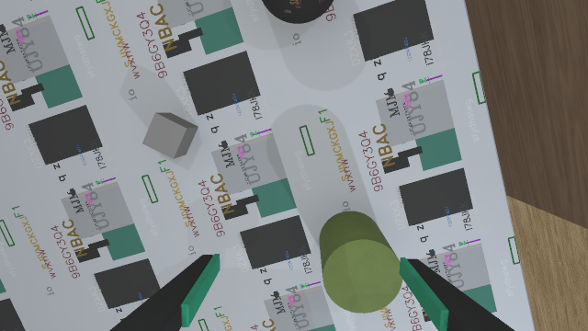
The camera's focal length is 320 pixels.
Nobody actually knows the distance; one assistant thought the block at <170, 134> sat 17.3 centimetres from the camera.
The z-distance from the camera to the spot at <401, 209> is 29.1 centimetres.
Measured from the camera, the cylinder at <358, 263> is 23 centimetres away.
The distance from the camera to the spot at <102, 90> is 28.3 centimetres.
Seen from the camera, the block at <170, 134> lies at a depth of 25.9 centimetres.
